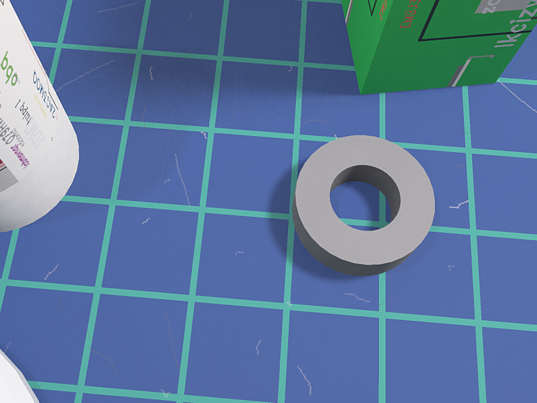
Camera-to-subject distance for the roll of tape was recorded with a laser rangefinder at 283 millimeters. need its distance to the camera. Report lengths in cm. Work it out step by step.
Distance from the camera = 28.3 cm (as stated)
No estimate is needed, so the answer is 28.3 cm.
